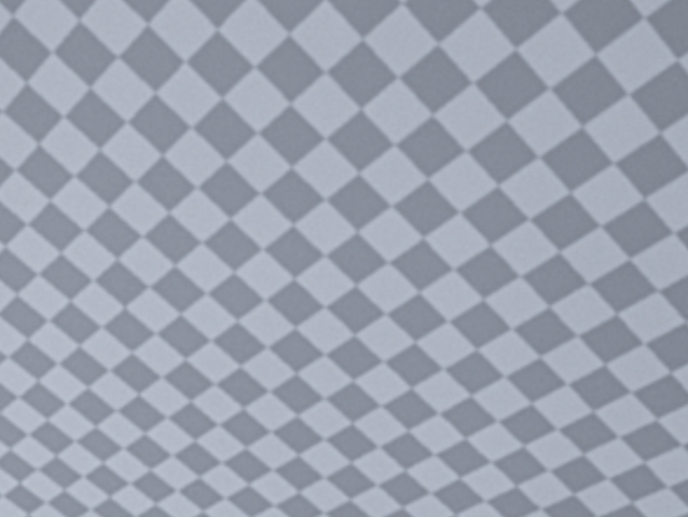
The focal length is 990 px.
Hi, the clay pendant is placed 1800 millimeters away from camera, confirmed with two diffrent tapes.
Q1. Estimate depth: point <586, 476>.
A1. 303 millimeters from the camera.

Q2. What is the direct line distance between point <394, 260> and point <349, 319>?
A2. 25 millimeters

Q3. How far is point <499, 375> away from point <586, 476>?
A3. I'd say 47 millimeters.

